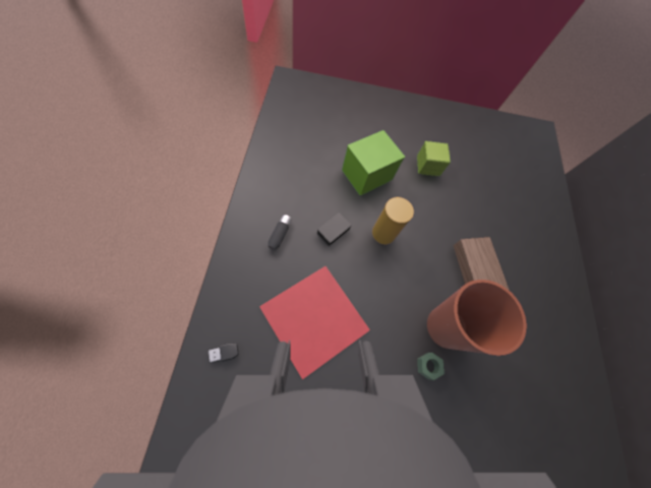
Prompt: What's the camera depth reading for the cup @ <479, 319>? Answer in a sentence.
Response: It's roughly 35.2 cm from the lens.

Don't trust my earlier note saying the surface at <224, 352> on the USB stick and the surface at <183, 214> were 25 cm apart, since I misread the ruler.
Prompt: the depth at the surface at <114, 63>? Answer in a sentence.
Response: I'd estimate 166.1 cm.

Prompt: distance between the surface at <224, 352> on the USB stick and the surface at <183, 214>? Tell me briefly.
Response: About 118.2 cm, straight-line.

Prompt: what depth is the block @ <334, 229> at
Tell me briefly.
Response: Roughly 39.7 cm.

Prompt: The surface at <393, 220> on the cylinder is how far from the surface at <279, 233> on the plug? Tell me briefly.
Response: Close to 14.5 cm.

